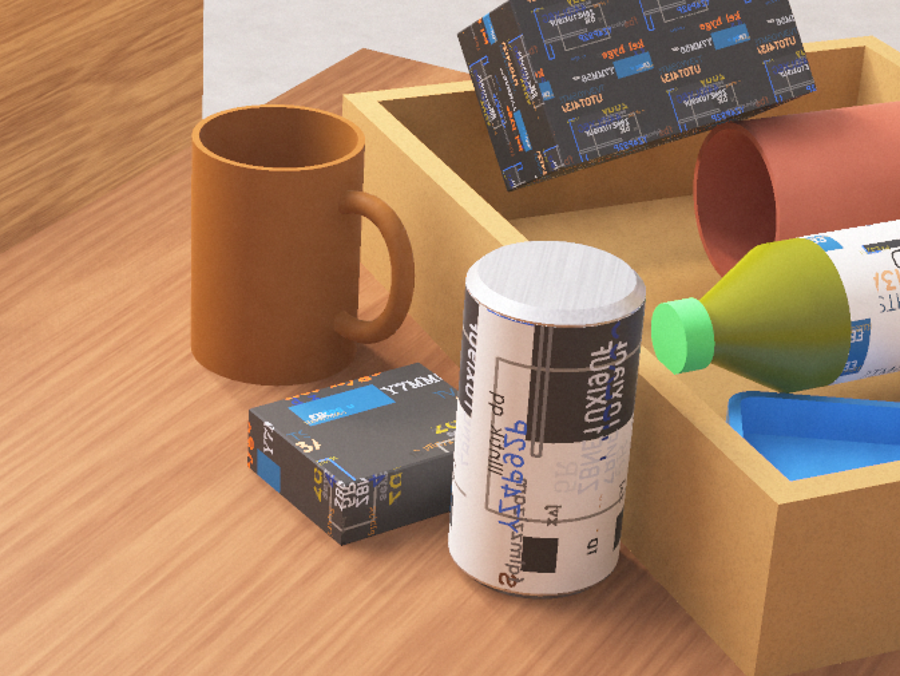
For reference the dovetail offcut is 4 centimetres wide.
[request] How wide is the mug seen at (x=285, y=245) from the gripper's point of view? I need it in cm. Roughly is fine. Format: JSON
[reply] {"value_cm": 10}
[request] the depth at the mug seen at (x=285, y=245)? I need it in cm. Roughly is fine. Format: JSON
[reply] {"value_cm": 102}
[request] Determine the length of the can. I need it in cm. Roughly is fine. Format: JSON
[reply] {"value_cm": 13}
